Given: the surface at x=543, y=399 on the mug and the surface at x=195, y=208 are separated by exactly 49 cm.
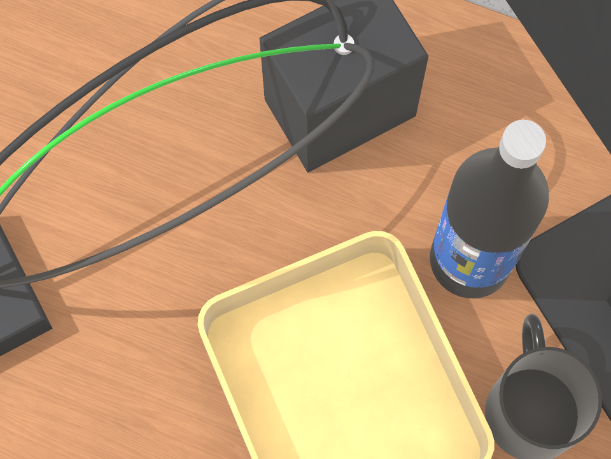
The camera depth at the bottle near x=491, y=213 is 127.3 cm.
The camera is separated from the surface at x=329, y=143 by 152.2 cm.
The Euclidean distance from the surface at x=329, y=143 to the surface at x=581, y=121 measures 33.3 cm.
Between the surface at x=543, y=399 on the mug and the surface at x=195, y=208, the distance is 49 cm.
